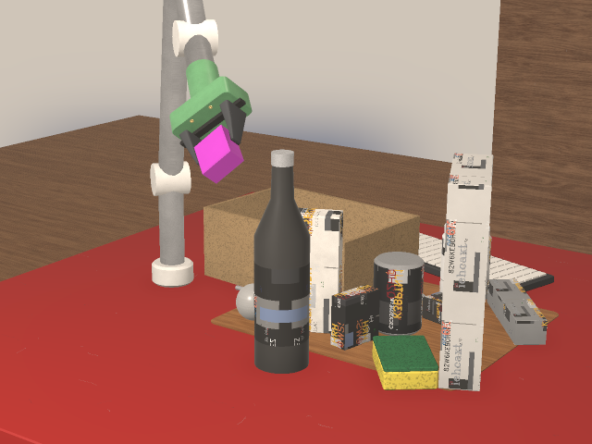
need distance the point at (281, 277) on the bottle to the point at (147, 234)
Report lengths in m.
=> I'd say 0.71 m.
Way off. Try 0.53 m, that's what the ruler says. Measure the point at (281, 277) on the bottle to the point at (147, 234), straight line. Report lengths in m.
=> Straight line: 0.53 m.
